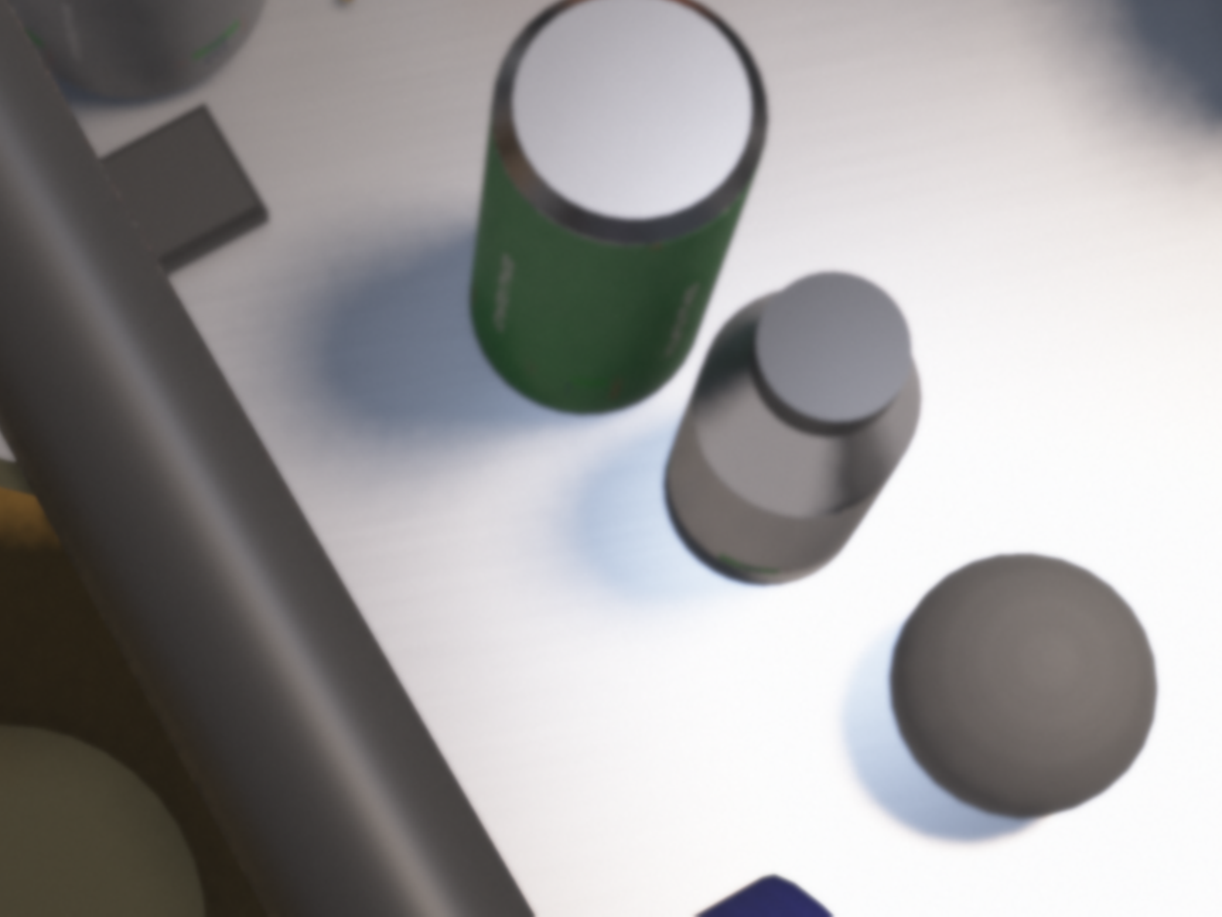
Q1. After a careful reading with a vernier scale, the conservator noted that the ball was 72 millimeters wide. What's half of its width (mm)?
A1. Going by the figure you gave, it's 36 millimeters.

